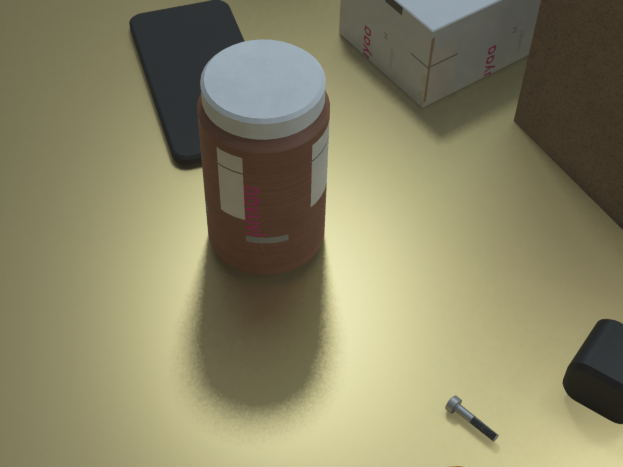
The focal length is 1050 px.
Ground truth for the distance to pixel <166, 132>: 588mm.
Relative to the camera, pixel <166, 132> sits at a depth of 588mm.
